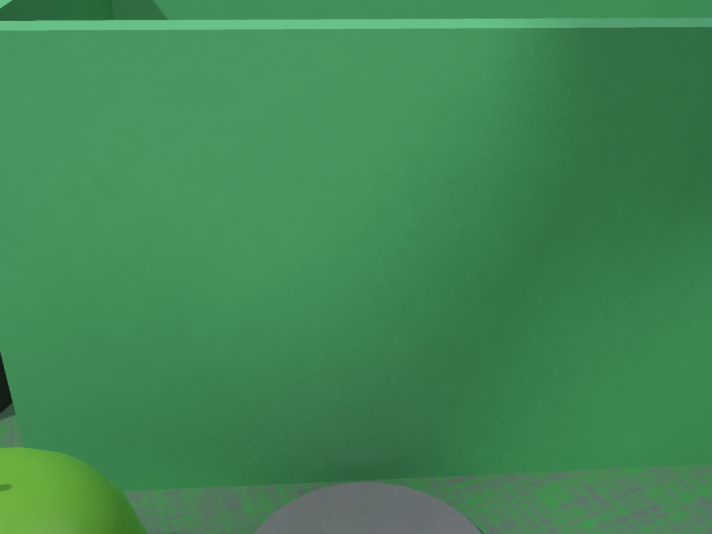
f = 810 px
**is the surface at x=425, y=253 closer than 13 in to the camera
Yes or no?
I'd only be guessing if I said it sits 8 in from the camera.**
yes

